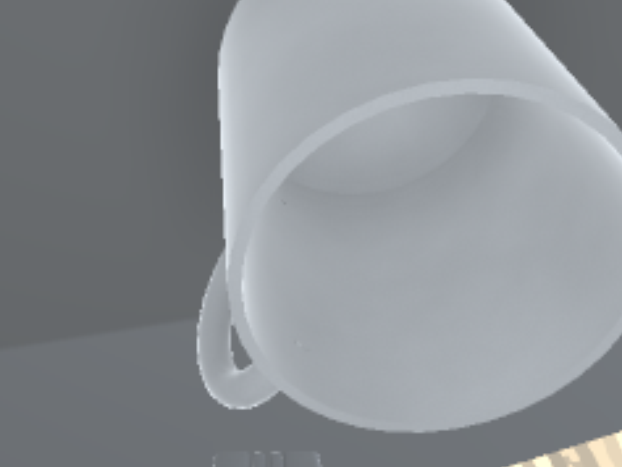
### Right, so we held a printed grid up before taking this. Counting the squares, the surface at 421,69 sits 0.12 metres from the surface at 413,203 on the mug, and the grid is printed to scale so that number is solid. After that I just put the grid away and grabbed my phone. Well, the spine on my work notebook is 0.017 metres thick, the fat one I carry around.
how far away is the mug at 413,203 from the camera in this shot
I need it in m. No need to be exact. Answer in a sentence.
The mug at 413,203 has a depth from the camera of 0.28 metres.

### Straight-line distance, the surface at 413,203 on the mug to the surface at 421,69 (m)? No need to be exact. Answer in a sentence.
The vector from the surface at 413,203 on the mug to the surface at 421,69 has a length of 0.12 metres.

